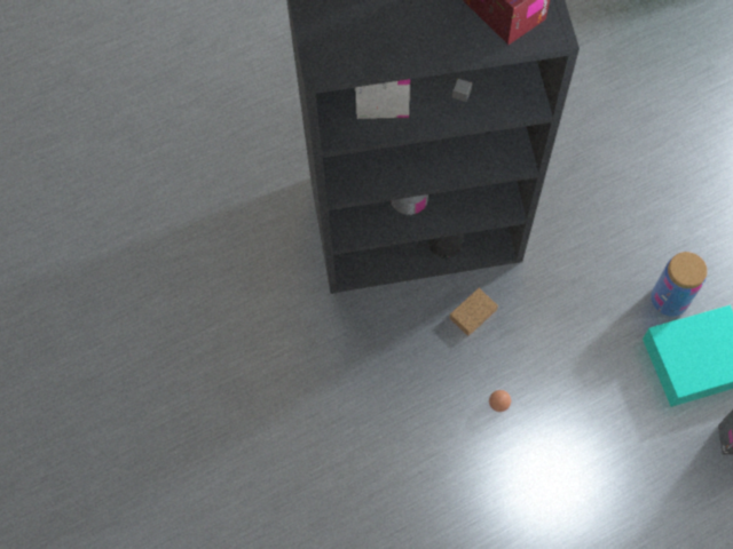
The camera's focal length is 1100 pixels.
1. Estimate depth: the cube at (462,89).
Maybe 5.2 ft.
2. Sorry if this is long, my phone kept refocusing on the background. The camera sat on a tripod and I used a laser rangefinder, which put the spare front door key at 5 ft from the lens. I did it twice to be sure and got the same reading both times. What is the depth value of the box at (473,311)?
I'd estimate 6.6 ft.
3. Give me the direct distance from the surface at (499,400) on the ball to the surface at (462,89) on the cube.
Approximately 2 ft.
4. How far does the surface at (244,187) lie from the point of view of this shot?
The surface at (244,187) sits about 7 ft away.
